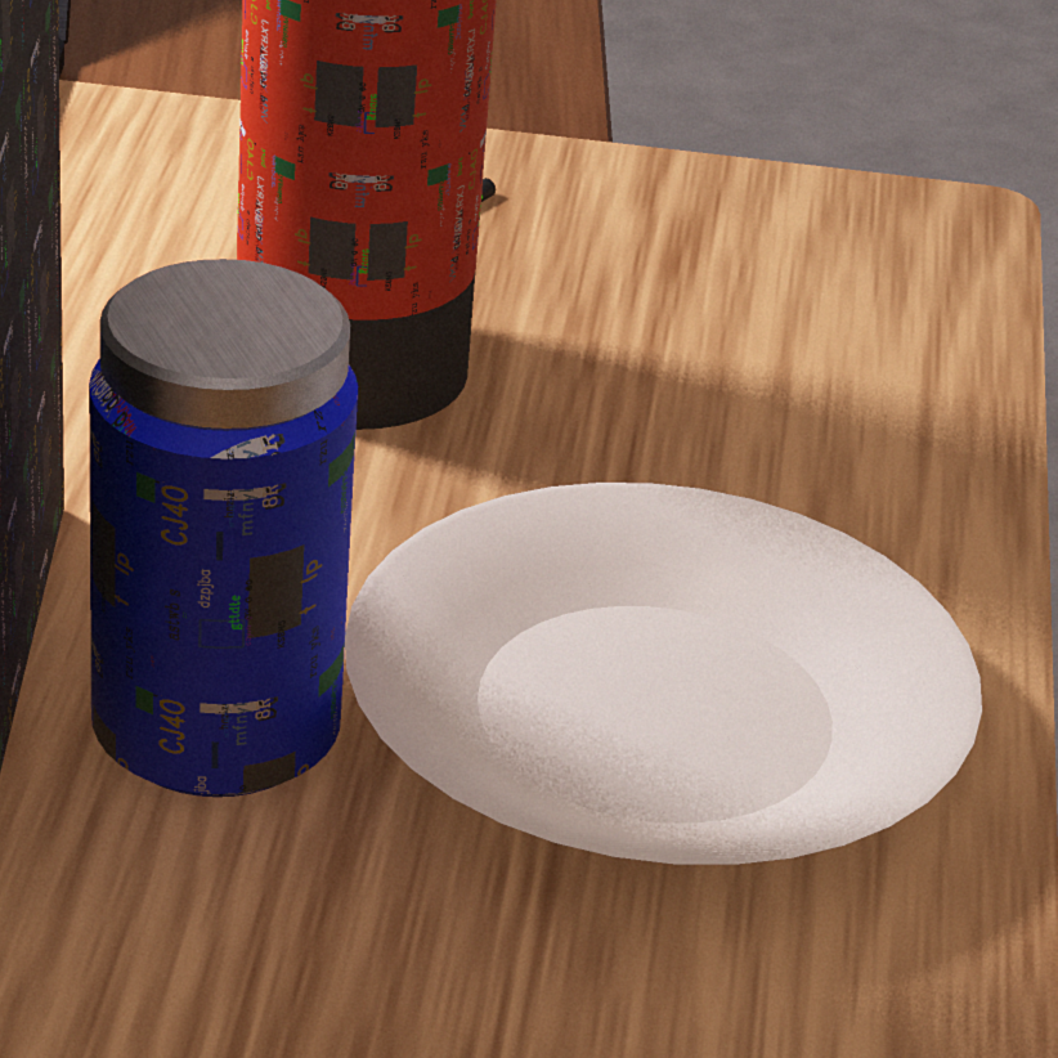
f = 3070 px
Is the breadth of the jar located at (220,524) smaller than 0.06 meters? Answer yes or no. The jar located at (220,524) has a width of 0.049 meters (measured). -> Yes
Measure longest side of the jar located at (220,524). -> It's 0.104 meters long.
